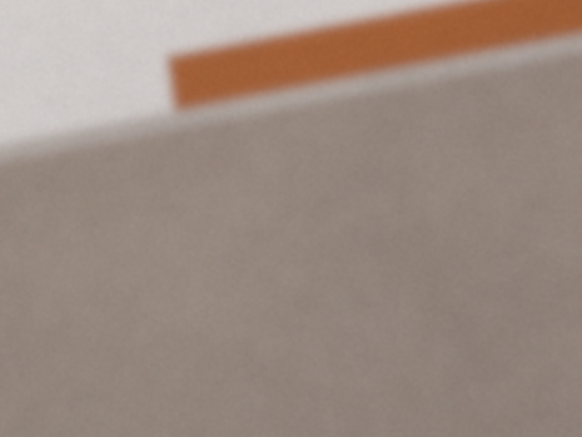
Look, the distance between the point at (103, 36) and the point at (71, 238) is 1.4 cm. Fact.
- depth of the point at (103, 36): 32.5 cm
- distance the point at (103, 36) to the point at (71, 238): 1.4 cm
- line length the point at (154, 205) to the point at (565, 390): 3.3 cm
